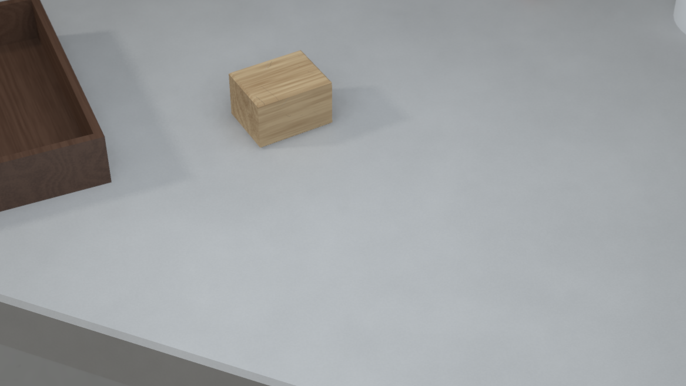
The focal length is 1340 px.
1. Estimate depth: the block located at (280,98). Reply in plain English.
I'd estimate 571 mm.
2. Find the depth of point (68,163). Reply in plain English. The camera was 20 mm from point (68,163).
20 mm can't be right. It looks like about 550 mm.
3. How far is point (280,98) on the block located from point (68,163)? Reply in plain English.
Just about 93 mm.
